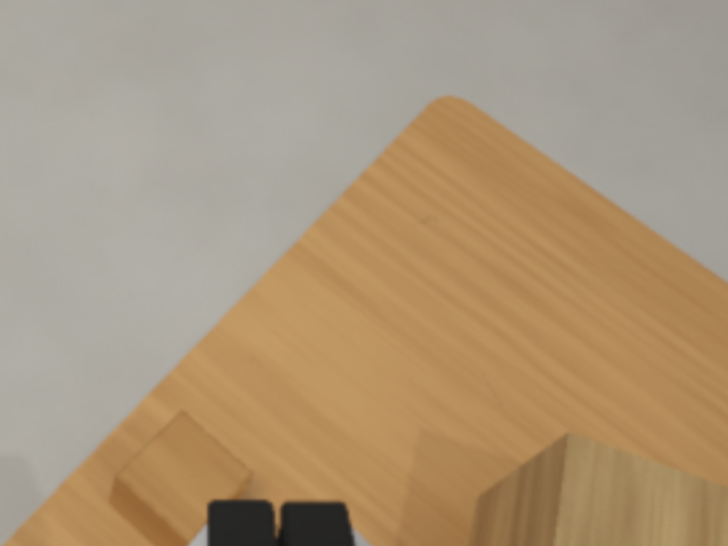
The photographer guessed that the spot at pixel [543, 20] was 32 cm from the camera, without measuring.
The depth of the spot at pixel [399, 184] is 31.4 cm.
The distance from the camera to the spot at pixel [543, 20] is 37.8 cm.
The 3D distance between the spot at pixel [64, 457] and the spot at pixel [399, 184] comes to 14.1 cm.
